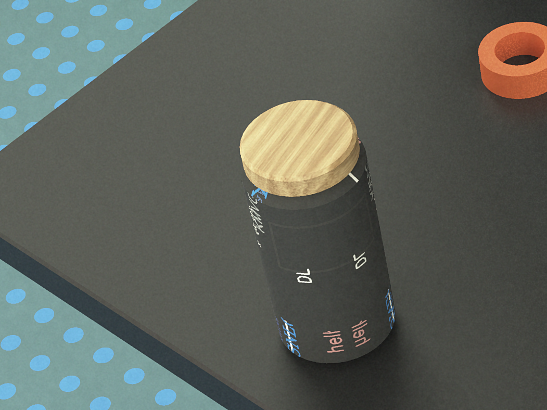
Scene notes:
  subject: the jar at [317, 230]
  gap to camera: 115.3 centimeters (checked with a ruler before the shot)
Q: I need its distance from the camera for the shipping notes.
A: 115.3 centimeters.
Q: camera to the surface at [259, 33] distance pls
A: Roughly 145.6 centimeters.
